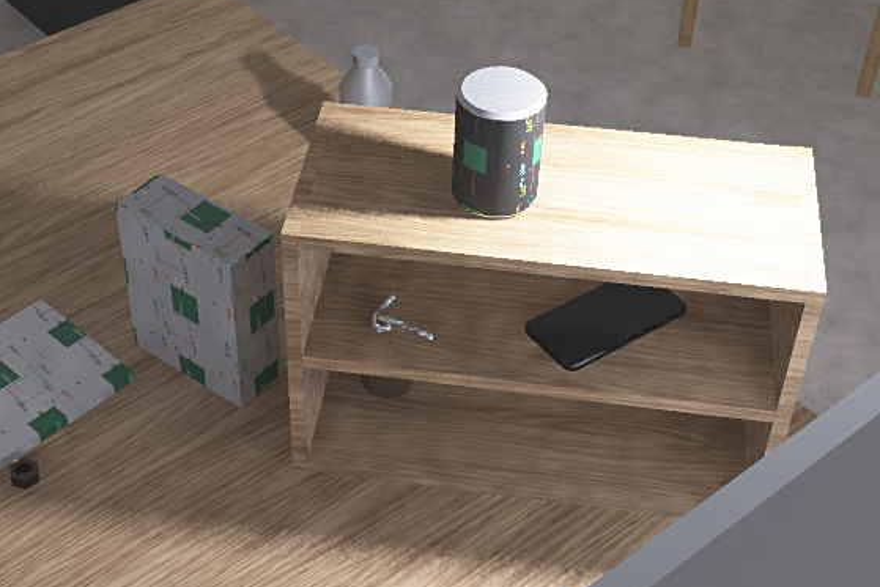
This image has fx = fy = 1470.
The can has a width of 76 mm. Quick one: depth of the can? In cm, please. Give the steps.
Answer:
Physical span = 7.6 cm (given)
Edges: (453, 140), (540, 144)
Apparent span = √((540 − 453)² + (144 − 140)²) = 87 px
Distance = focal length × physical span ÷ apparent span = 1470 × 7.6 ÷ 87 = 128.4 cm
